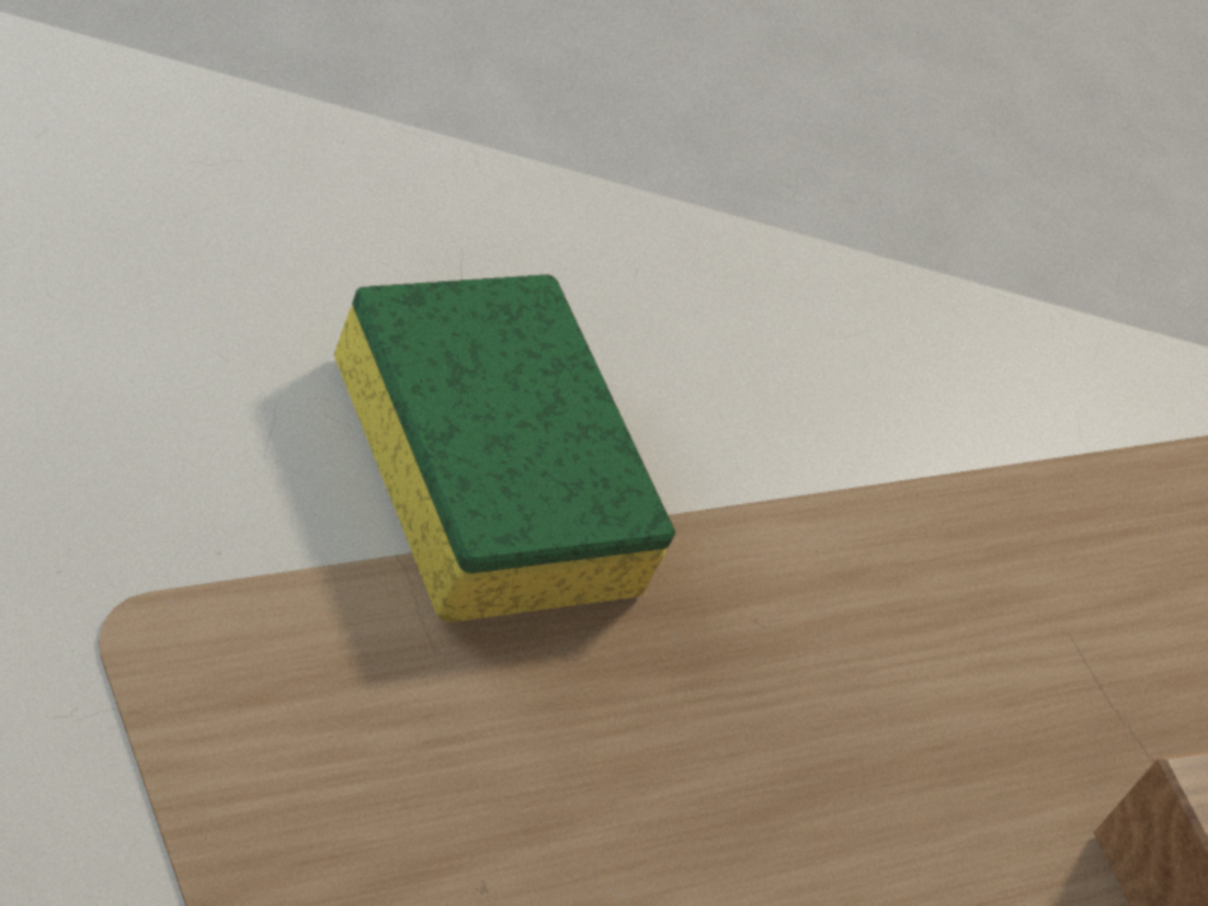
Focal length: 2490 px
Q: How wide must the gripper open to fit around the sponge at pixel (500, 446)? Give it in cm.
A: 6.1 cm.
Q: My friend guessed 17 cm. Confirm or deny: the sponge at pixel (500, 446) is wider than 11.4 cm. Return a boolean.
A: False
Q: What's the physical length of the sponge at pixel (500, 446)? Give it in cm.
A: 9.1 cm.
